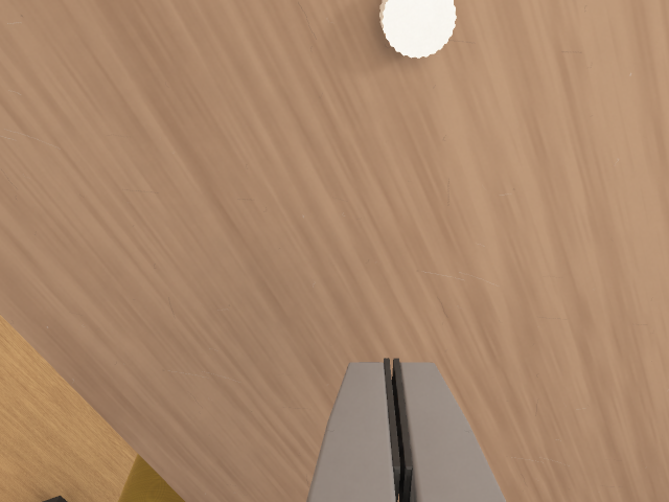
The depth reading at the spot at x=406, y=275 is 30.9 centimetres.
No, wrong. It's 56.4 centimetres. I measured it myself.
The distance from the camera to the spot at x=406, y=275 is 56.4 centimetres.
